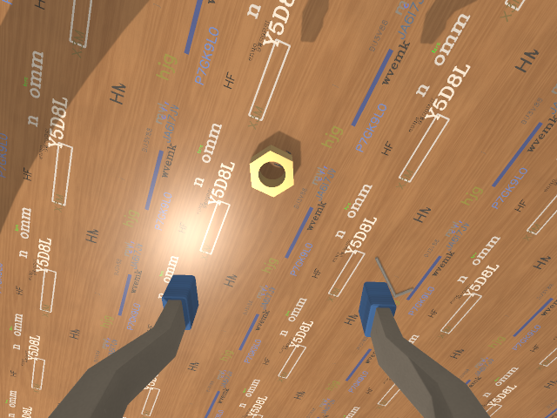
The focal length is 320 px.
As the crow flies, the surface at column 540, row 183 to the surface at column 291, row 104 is 10 inches.
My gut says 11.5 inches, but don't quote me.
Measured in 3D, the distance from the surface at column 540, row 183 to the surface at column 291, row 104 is 10 inches.
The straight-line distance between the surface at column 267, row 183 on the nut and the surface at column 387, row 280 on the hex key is 7.1 inches.
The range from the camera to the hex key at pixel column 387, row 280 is 14.3 inches.
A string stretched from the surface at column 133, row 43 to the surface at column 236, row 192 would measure 6 inches.
